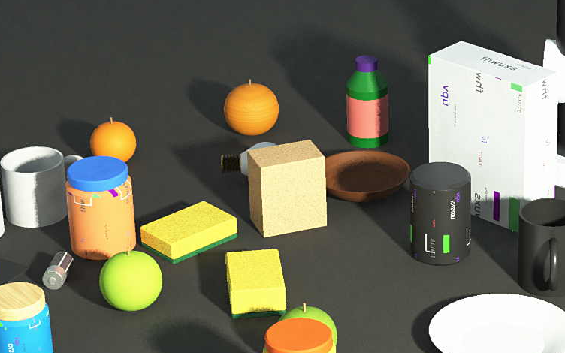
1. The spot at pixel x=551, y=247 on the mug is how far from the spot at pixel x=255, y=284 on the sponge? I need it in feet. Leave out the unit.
1.1
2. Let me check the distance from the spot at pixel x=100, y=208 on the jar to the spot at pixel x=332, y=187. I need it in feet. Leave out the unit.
1.1
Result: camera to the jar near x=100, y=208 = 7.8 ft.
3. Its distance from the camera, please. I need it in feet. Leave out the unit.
7.8
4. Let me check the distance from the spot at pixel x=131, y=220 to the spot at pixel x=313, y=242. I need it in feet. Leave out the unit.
0.8
